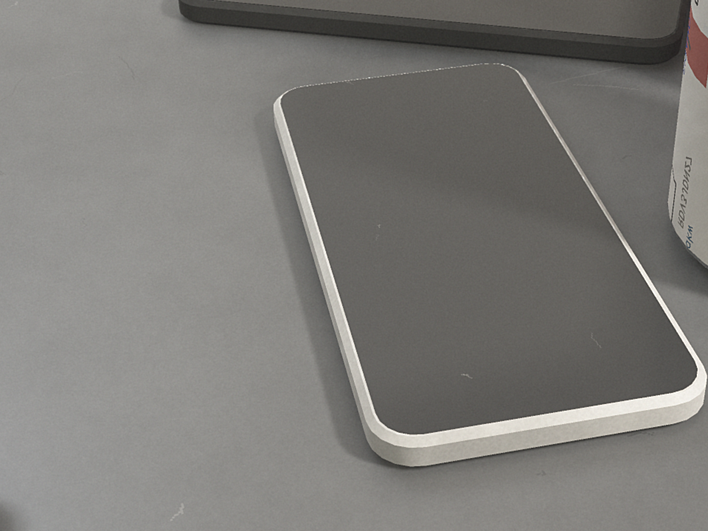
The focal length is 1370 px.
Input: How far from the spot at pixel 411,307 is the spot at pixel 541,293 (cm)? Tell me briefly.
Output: About 2.9 cm apart.
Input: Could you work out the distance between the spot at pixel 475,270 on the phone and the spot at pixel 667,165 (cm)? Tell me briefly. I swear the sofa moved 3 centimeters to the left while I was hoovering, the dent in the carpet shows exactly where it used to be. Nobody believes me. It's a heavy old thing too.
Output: Estimated: 7.7 cm.
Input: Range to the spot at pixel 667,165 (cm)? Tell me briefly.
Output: The depth is 35.5 cm.
